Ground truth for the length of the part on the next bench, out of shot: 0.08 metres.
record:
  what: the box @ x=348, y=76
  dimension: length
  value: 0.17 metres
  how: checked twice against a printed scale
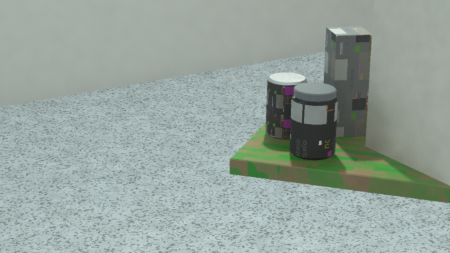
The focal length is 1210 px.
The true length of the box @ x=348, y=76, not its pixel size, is 0.17 metres.
